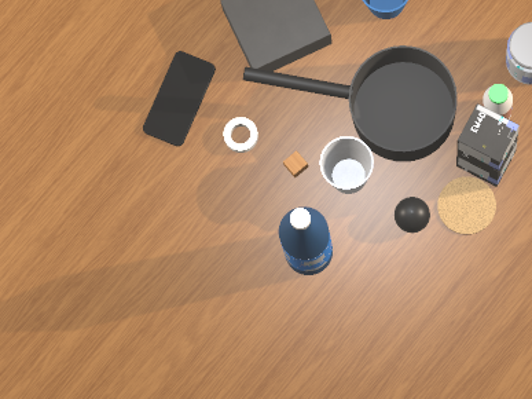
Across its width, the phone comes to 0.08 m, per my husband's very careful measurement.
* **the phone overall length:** 0.17 m
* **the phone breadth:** 0.08 m
